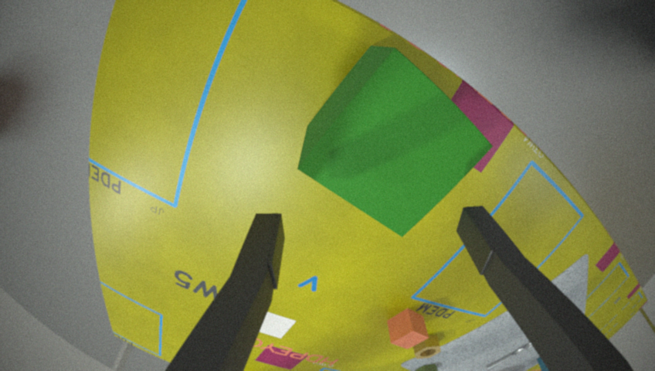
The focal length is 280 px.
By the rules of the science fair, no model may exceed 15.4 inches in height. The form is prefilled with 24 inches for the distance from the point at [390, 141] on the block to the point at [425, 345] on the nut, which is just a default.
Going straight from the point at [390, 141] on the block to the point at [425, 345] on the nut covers 11 inches.
